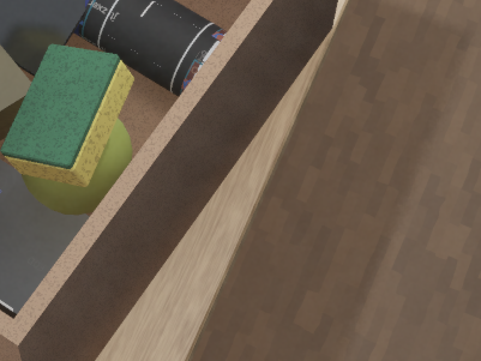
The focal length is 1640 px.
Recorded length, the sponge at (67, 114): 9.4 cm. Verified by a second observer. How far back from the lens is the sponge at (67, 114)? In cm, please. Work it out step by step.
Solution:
True size ≈ 9.4 cm (from the question)
Endpoints: (40, 176), (95, 51)
Size in pixels = √((95 - 40)² + (176 - 51)²) = 137 px
Distance from the camera = focal length · true size / size in pixels = 1640 · 9.4 / 137 = 112.5 cm
